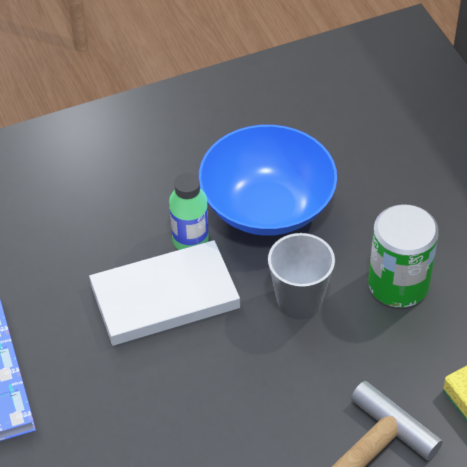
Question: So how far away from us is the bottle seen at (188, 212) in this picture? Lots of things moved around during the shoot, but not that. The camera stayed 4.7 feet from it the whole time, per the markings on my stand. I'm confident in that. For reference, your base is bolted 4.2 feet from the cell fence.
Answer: 4.7 feet.

